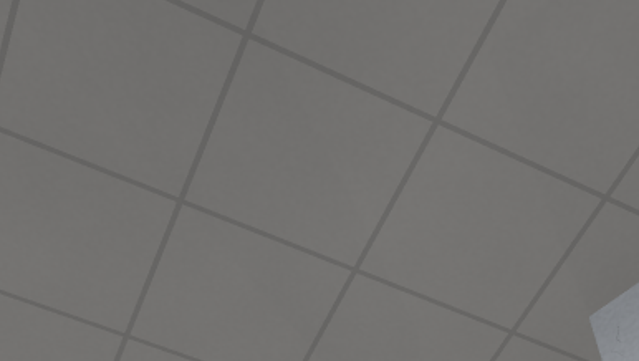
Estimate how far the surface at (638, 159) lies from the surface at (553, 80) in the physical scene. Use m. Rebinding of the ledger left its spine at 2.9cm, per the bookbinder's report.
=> 0.016
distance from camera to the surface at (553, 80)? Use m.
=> 0.097
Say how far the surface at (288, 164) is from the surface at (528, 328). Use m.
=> 0.043
